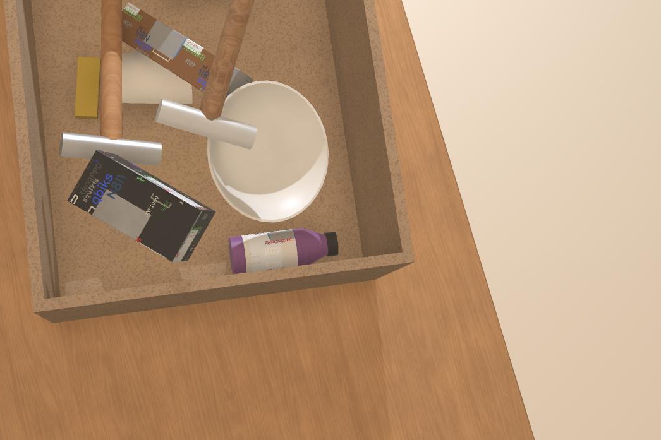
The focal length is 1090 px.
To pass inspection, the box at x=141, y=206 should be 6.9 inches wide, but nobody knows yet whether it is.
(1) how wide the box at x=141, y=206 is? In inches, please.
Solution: 2.7 inches
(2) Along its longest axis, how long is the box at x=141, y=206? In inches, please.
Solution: 5.6 inches
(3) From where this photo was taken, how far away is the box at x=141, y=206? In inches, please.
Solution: 44.7 inches
